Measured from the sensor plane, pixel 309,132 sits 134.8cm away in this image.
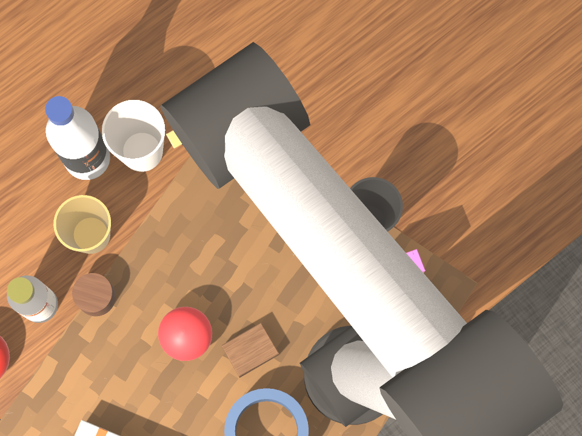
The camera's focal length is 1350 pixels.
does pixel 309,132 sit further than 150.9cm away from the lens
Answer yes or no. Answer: No.
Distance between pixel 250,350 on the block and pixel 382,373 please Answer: ~37.6cm.
